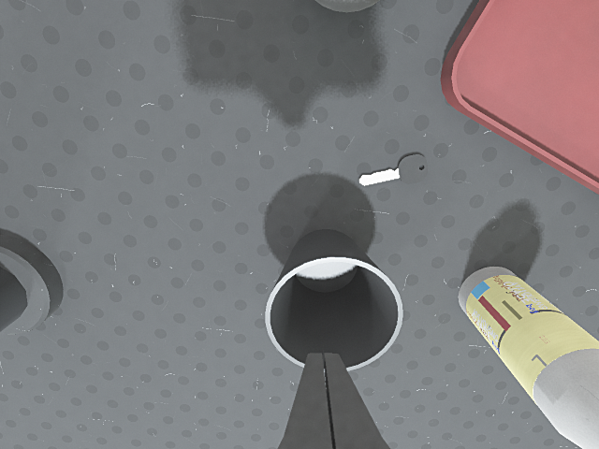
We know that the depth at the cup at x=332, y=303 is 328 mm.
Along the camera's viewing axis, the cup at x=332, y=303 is 328 mm out.
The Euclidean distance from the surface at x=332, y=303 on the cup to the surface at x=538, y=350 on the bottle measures 168 mm.
